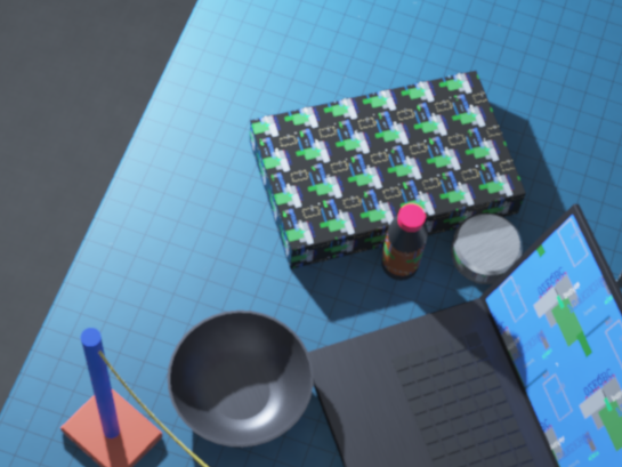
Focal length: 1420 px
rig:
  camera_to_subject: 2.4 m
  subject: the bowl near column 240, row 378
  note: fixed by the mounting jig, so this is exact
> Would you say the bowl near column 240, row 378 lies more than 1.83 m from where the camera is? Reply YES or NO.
YES
